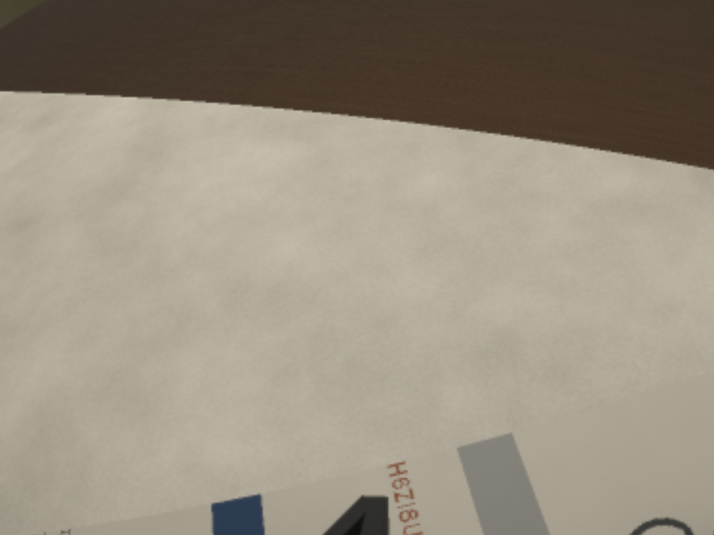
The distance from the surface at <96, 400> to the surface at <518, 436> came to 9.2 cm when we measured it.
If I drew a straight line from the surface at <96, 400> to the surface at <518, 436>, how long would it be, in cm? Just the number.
9.2
